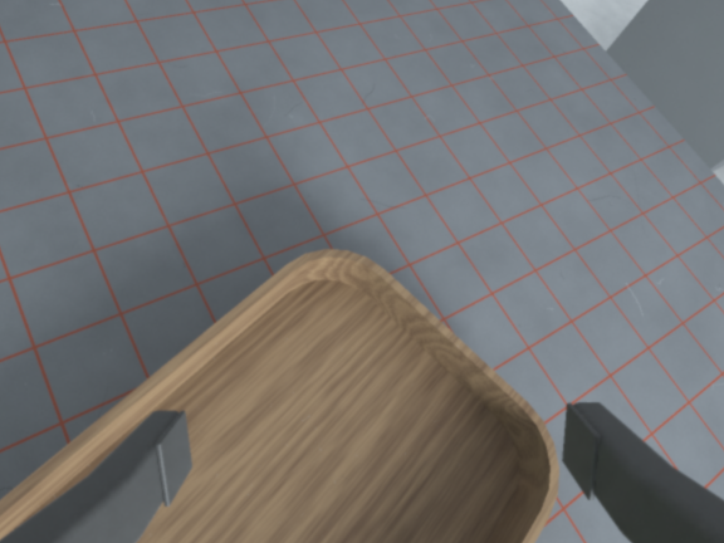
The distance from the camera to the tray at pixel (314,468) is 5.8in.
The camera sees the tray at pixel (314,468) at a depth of 5.8in.
